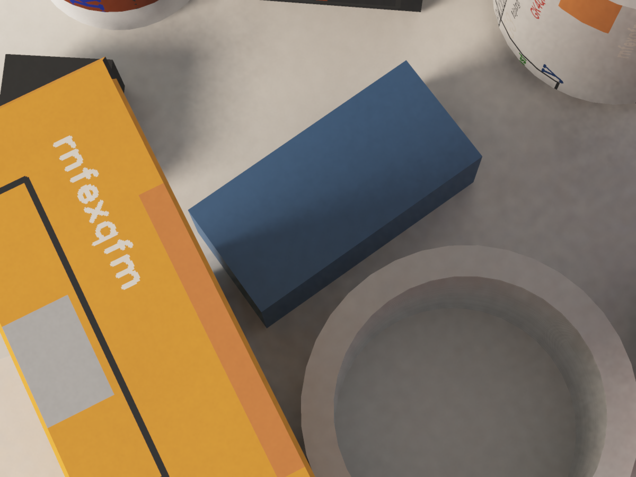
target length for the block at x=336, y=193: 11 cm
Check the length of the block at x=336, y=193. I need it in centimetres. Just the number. 8.5
